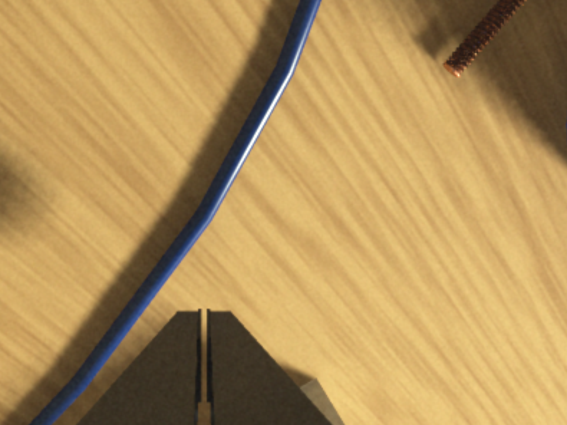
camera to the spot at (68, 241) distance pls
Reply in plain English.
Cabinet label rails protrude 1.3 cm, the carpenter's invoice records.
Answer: Its depth is about 15.7 cm.
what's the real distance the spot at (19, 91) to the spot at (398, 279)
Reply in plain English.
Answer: Roughly 10.8 cm in a straight line.
